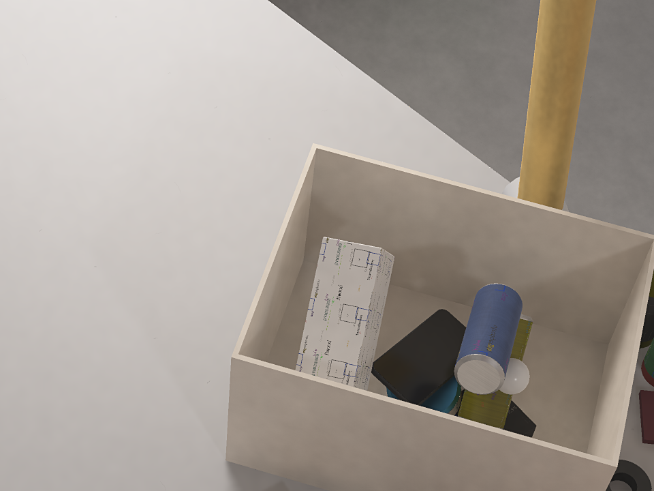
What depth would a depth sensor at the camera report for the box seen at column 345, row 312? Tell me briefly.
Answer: Estimated at 5.2 feet.
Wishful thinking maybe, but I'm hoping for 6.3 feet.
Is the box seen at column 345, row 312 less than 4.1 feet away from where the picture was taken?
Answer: no
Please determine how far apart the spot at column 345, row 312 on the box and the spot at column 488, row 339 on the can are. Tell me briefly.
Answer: Straight line: 0.5 feet.
